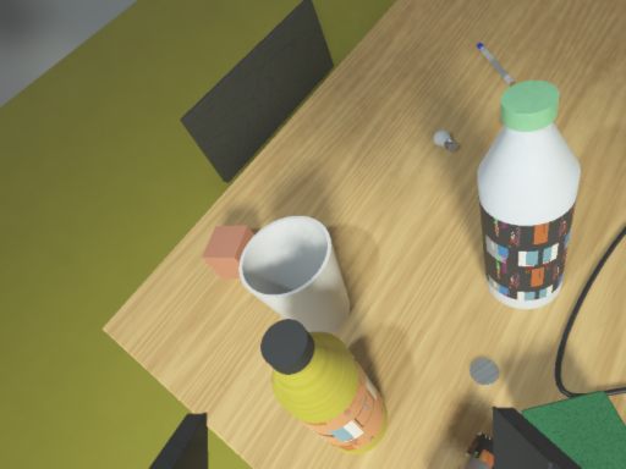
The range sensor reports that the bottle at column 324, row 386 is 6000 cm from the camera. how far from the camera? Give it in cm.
It looks closer to 26.3 cm, so I'd double-check that 6000 cm.

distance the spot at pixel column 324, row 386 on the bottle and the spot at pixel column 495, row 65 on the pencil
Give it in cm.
50.8 cm

